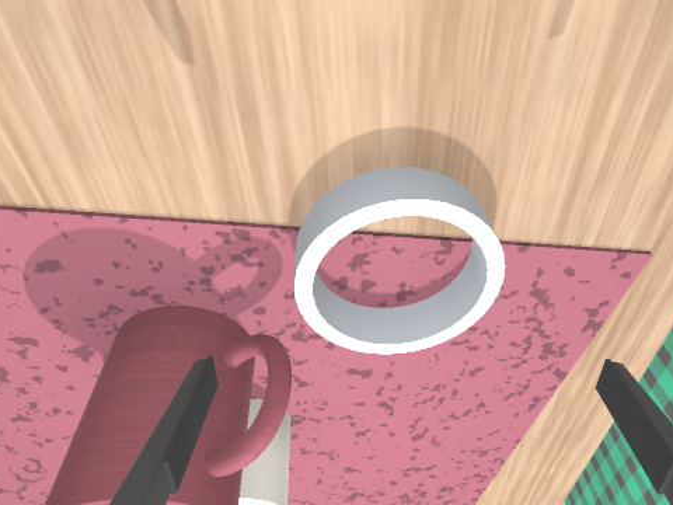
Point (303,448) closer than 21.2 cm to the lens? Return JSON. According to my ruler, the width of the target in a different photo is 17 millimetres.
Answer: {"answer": false}
